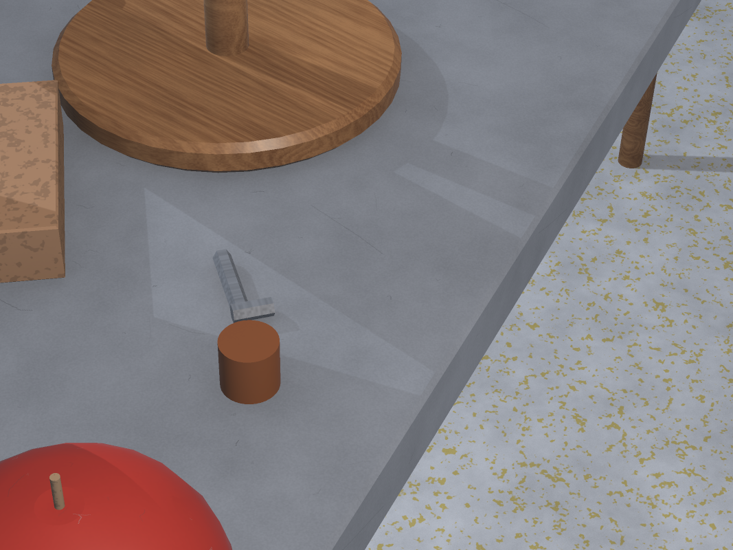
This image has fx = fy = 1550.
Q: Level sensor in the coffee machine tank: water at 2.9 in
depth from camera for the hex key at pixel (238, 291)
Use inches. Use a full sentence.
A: Measured from the camera, the hex key at pixel (238, 291) is 21.1 in away.
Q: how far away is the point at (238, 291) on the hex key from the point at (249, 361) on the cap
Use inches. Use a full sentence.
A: The point at (249, 361) on the cap and the point at (238, 291) on the hex key are 2 in apart.
